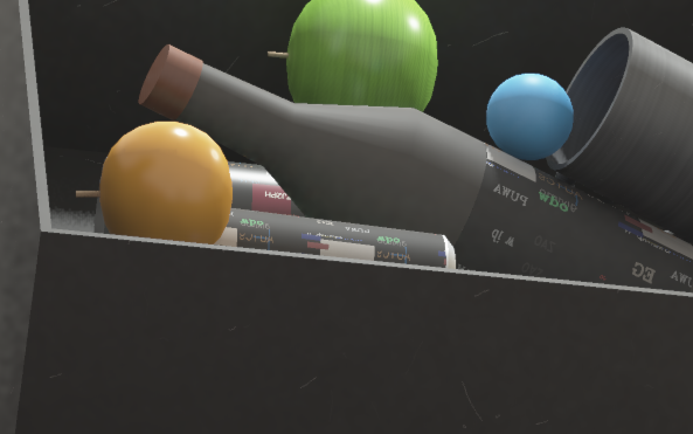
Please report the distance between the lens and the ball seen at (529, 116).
About 2.11 metres

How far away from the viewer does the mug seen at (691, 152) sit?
About 2.1 metres

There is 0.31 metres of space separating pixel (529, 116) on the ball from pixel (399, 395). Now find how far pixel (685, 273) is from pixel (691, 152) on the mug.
About 0.06 metres

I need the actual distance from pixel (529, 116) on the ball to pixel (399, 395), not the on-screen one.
0.31 metres

